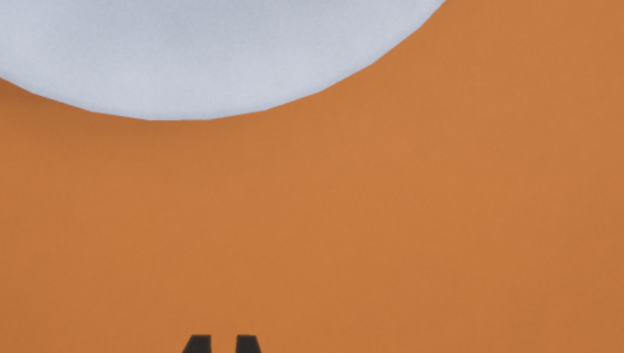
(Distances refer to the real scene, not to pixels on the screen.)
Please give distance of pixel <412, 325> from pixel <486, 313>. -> 2.6 centimeters
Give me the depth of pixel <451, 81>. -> 26.6 centimeters
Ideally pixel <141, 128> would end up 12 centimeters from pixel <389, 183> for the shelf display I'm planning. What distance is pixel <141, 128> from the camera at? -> 26.8 centimeters
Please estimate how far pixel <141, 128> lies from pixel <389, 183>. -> 8.1 centimeters
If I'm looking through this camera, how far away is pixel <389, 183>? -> 28.2 centimeters
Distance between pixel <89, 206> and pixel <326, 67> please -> 9.5 centimeters
